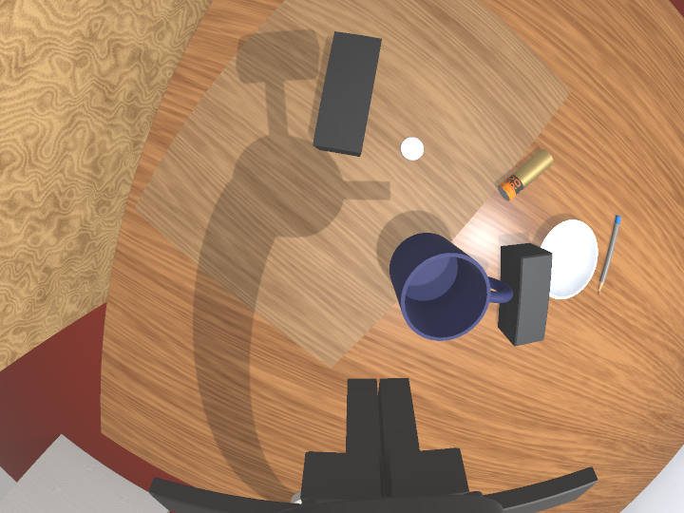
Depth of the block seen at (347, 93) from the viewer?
0.226 m.

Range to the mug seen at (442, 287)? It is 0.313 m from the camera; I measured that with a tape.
0.313 m.

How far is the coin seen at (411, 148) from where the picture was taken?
0.283 m.

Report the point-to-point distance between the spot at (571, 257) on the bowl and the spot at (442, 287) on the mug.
0.158 m.

